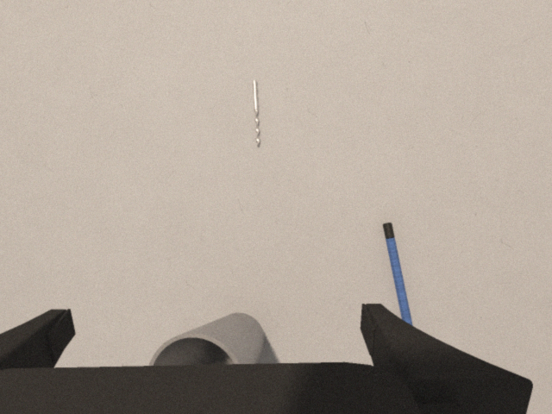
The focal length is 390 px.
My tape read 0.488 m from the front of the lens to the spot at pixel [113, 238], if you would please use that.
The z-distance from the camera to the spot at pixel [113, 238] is 0.488 m.
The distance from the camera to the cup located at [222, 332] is 0.344 m.
